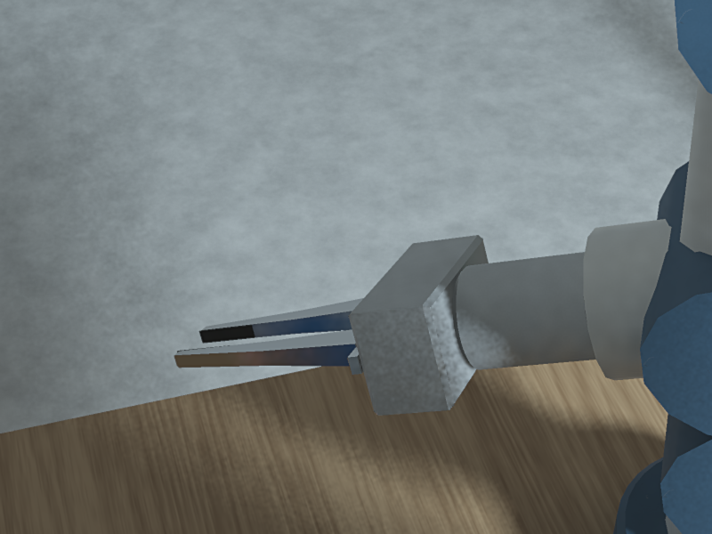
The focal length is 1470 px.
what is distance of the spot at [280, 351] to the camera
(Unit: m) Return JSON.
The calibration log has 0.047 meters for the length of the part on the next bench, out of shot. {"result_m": 0.736}
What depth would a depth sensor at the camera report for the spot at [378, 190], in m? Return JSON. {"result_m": 2.437}
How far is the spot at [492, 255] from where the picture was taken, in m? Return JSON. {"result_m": 2.319}
